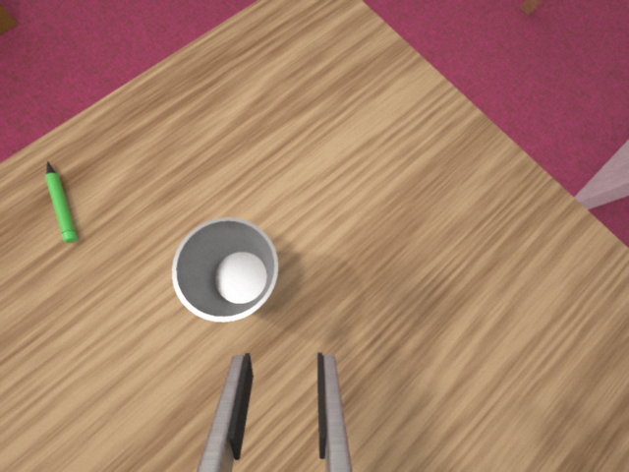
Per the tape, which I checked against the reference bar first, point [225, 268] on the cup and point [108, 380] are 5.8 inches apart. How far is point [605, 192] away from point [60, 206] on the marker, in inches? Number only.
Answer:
54.5
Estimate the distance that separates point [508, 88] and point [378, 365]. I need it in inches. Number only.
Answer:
55.3
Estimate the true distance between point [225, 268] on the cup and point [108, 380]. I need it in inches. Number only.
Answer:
5.8
